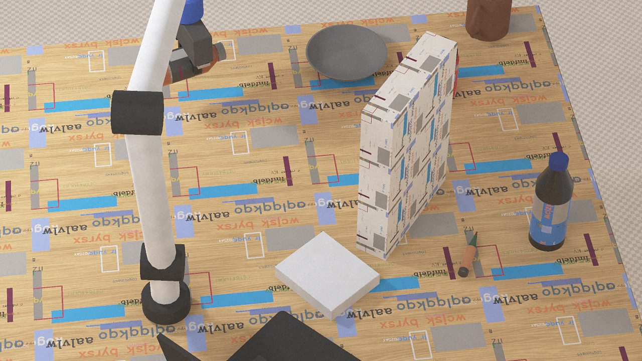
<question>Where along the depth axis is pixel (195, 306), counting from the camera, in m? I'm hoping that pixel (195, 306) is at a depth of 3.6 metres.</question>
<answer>About 2.69 metres.</answer>
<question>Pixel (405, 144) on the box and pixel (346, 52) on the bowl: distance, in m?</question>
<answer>Close to 0.5 metres.</answer>
